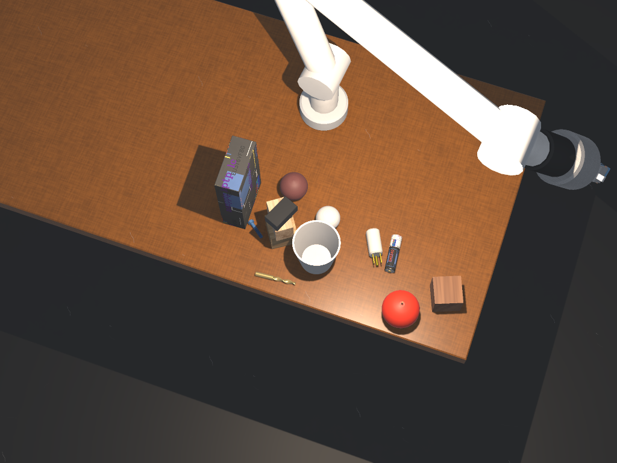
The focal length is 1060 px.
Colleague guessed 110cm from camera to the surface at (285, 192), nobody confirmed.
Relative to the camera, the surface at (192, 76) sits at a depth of 197cm.
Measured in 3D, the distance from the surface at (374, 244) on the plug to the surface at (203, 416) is 90cm.
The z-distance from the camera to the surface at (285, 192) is 185cm.
